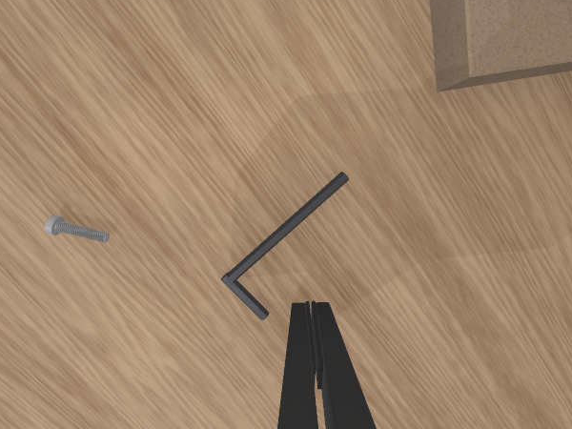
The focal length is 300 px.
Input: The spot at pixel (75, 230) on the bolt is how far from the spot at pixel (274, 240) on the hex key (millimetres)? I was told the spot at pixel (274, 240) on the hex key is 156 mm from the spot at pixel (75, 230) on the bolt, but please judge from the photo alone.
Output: The distance from the spot at pixel (274, 240) on the hex key to the spot at pixel (75, 230) on the bolt is 77 mm.
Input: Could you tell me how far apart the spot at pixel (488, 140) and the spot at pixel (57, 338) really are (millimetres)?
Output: The direct distance between the spot at pixel (488, 140) and the spot at pixel (57, 338) works out to 203 mm.
